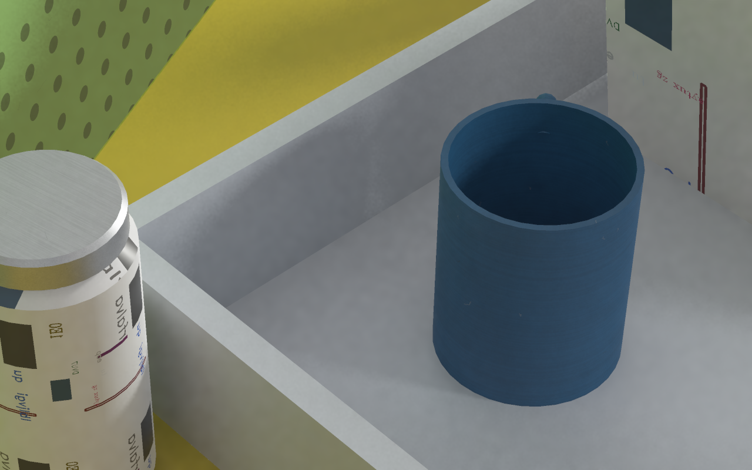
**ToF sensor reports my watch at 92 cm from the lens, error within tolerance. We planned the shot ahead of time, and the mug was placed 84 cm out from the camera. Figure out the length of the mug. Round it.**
13 cm

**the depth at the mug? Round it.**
84 cm

